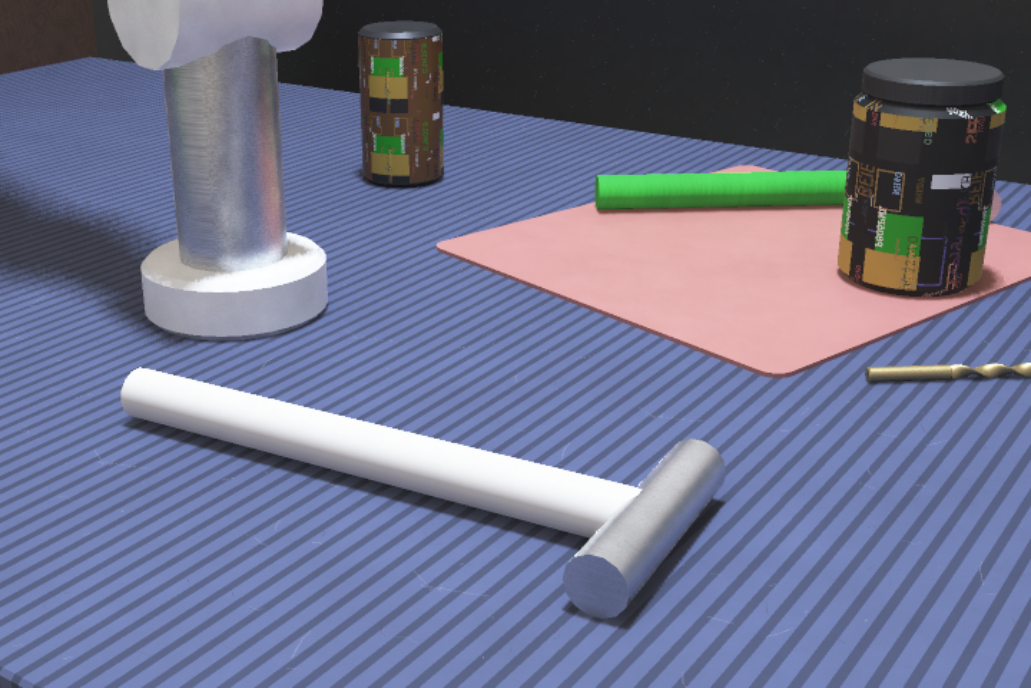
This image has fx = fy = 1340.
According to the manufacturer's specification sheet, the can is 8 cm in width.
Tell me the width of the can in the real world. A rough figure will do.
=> 8 cm
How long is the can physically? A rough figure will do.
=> 16 cm
